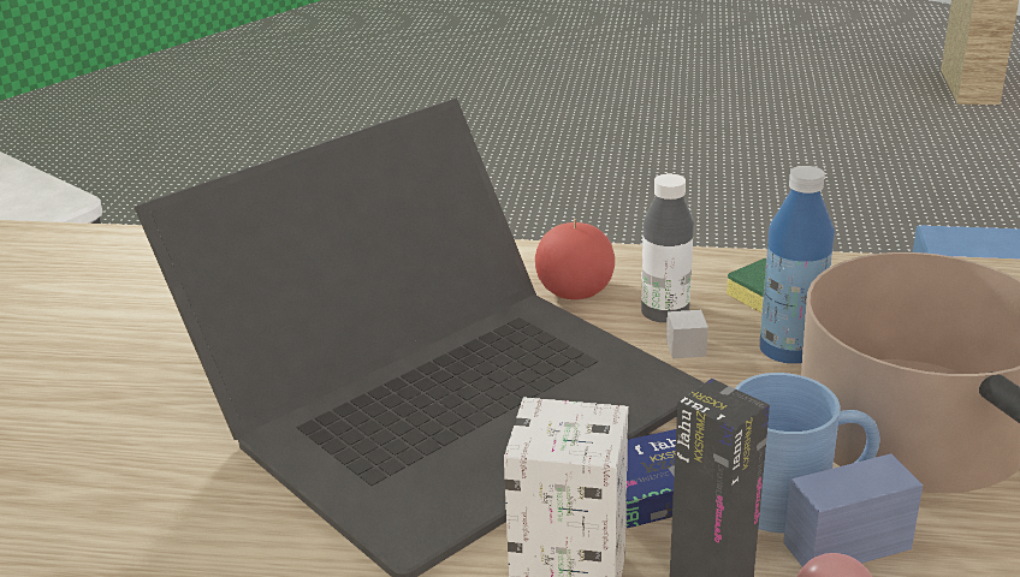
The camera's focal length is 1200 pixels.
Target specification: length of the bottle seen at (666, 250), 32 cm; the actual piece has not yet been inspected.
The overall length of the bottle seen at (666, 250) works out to 15.1 cm.
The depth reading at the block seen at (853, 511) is 86.2 cm.
